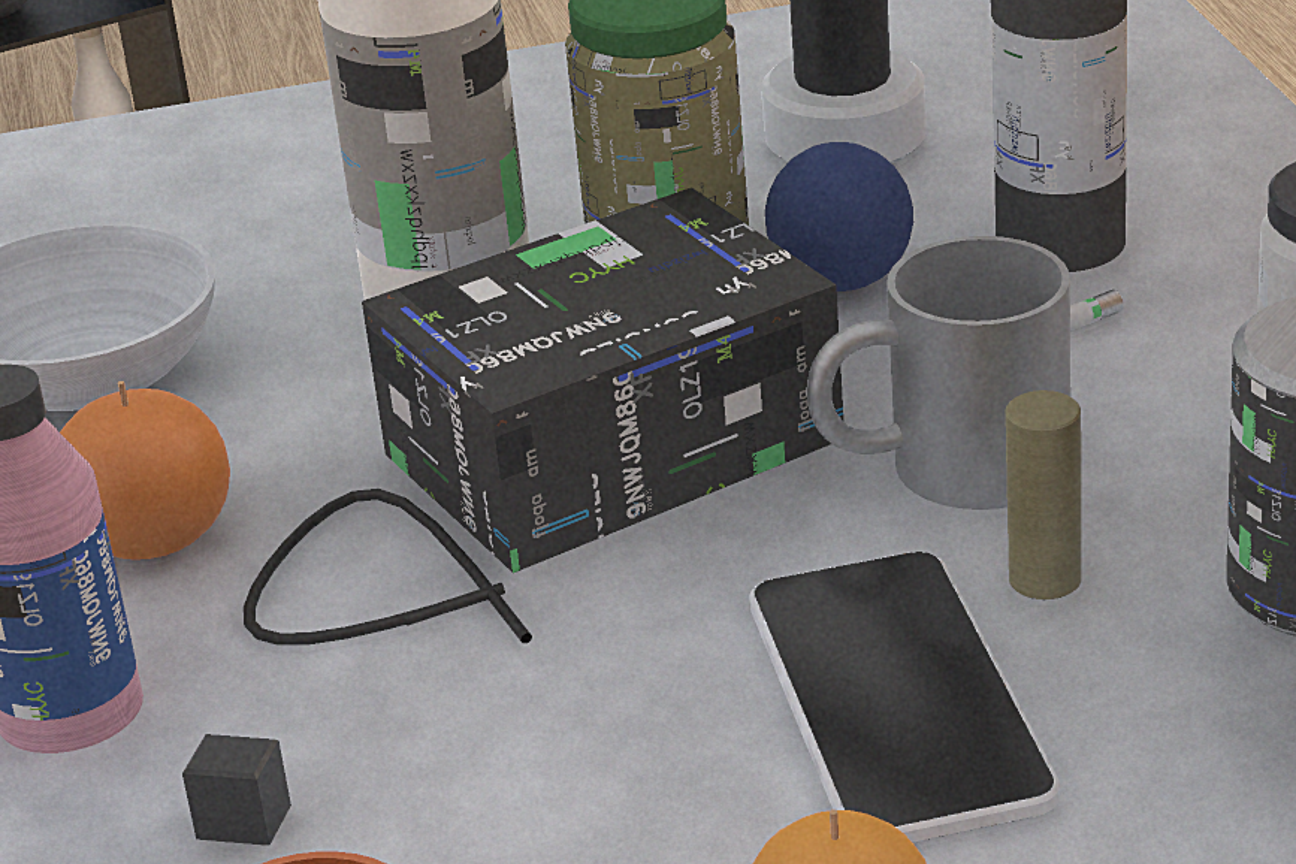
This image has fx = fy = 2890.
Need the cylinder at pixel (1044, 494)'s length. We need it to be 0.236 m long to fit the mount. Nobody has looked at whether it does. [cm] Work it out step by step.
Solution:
Depth ≈ 107.9 cm
Edge pixels: (1042, 390), (1045, 598)
Apparent span = √((1045 − 1042)² + (598 − 390)²) = 208 px
Real span = depth × apparent span / focal length = 107.9 × 208 / 2890 = 7.8 cm
